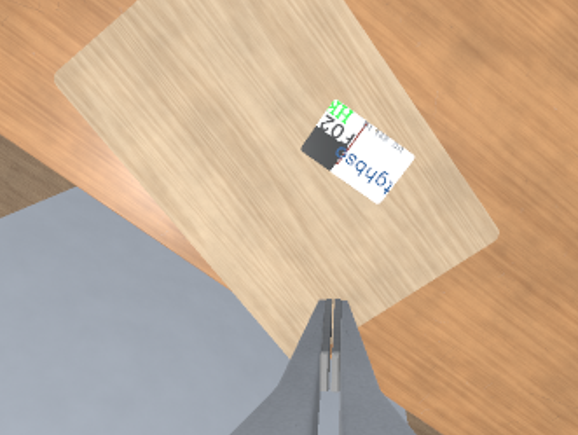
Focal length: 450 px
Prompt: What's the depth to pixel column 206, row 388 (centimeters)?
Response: ~80.3 centimeters

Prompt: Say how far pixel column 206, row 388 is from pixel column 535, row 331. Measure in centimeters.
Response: ~56.9 centimeters

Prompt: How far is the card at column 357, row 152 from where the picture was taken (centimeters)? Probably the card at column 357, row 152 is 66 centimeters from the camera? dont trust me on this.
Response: ~38.3 centimeters

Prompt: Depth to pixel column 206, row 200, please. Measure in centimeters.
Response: ~41.4 centimeters

